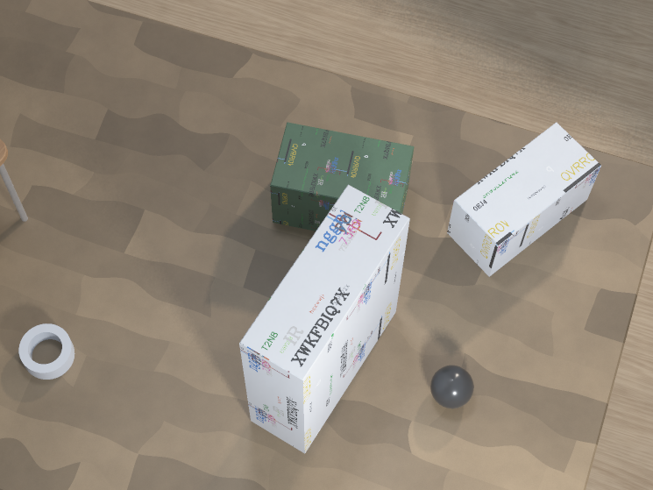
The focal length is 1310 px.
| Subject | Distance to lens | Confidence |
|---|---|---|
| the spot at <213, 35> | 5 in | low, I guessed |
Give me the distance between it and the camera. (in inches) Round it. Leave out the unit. 84
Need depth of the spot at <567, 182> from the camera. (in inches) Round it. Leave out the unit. 48
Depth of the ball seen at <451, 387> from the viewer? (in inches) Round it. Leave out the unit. 46
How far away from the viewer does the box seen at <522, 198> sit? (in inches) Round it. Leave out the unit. 48
